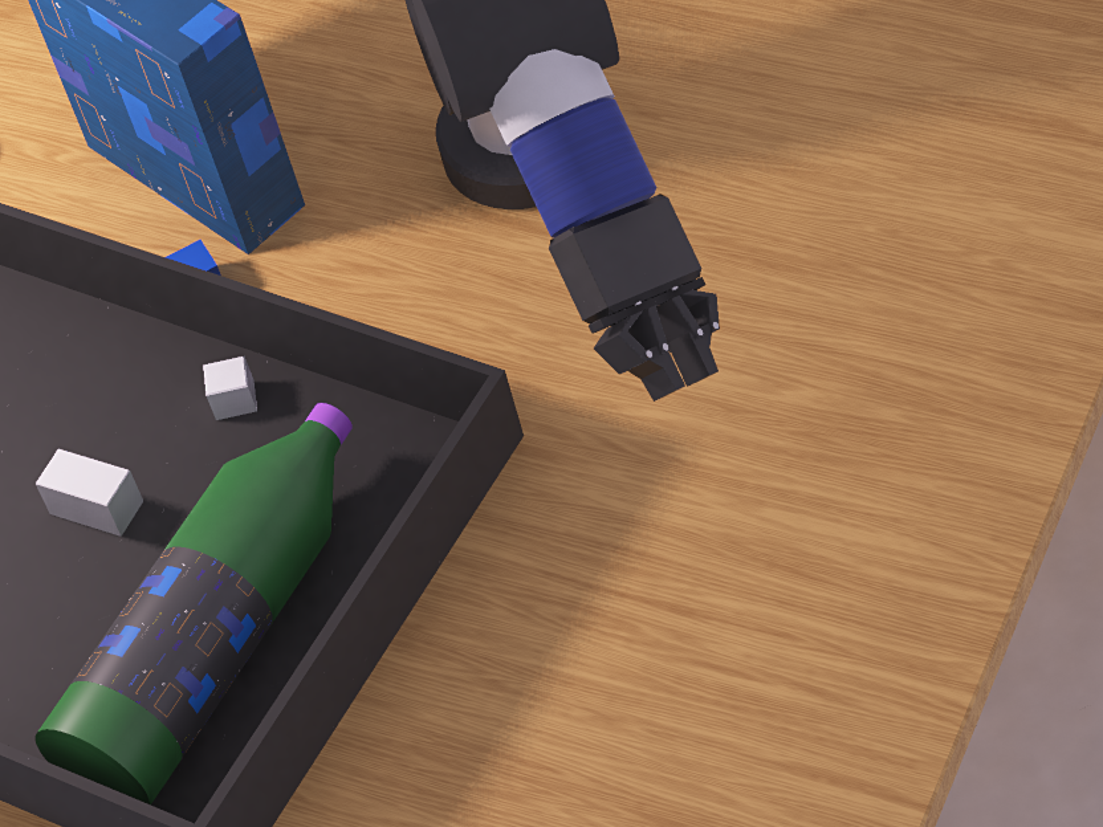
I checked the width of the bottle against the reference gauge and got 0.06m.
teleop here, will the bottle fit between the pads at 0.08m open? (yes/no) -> yes
